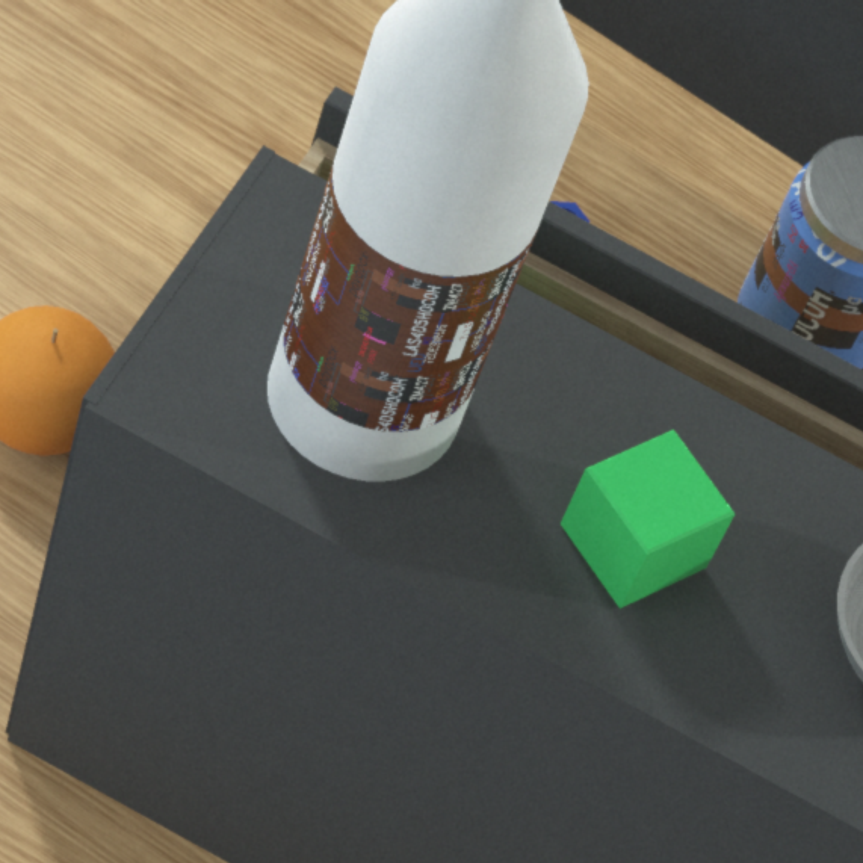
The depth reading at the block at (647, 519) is 1.5 meters.
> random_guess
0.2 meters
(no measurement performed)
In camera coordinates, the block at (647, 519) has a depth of 1.5 meters.
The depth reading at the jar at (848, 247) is 1.9 meters.
